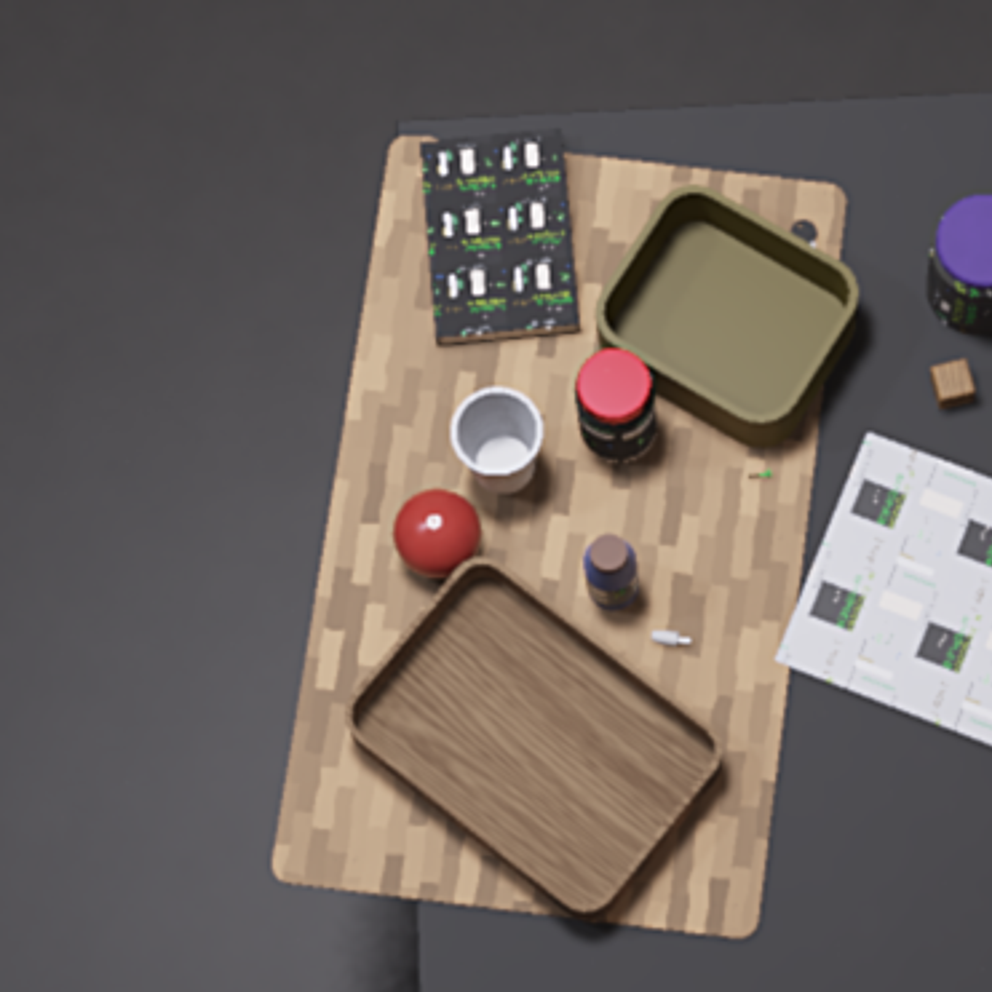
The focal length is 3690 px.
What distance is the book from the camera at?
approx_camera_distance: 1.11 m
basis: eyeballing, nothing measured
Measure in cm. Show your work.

Actual size ≈ 18.1 cm
Edges: (489, 134), (508, 337)
Apparent size = √((508 - 489)² + (337 - 134)²) = 204 px
Distance = focal length · actual size / apparent size = 3690 · 18.1 / 204 = 327.4 cm
